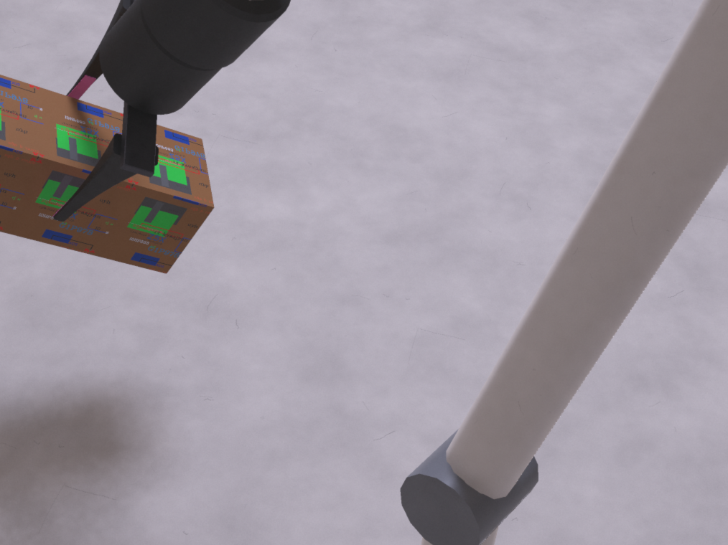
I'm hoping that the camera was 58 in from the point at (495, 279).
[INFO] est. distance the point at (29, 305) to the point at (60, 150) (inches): 11.7
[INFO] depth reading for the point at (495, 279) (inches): 46.3
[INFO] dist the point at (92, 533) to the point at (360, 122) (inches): 22.7
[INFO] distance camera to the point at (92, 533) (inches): 36.4
